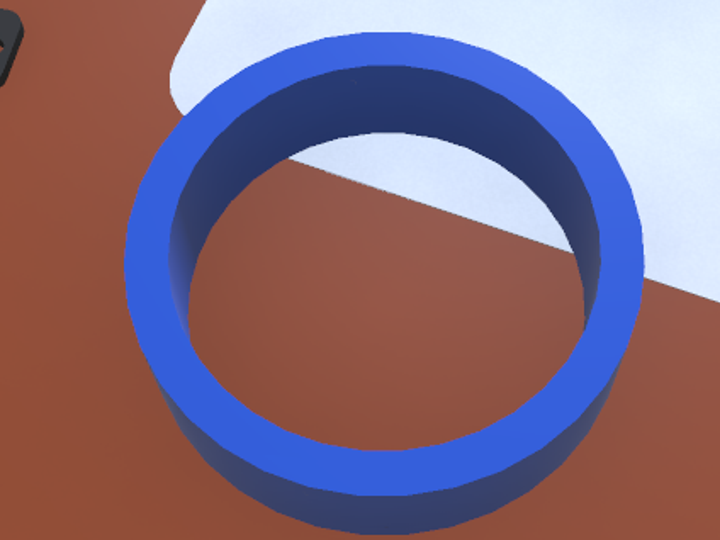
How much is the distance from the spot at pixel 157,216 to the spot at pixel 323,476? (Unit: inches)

2.2 in.

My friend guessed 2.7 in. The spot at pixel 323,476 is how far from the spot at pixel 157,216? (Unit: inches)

2.2 in.

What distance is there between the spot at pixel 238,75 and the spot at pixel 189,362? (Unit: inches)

2.3 in.

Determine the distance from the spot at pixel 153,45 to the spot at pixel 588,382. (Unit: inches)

4.8 in.

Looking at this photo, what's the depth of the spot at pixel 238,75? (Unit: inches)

10.1 in.

